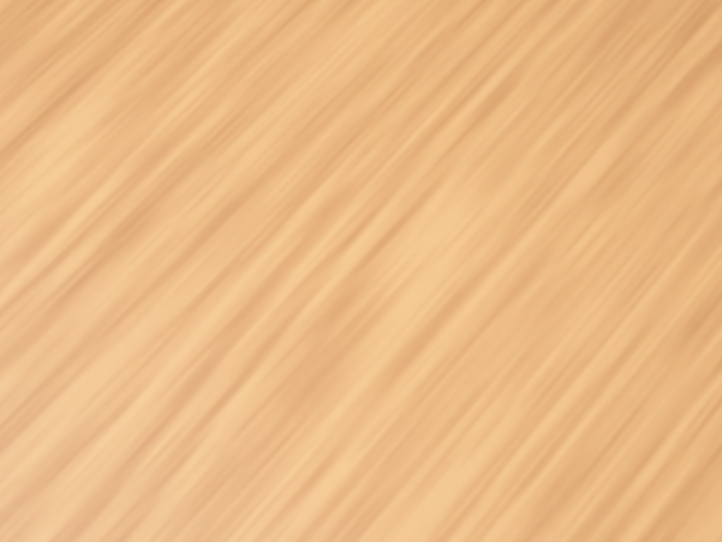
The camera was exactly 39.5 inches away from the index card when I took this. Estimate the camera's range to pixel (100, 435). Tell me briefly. Roughly 10.7 inches from the viewpoint.
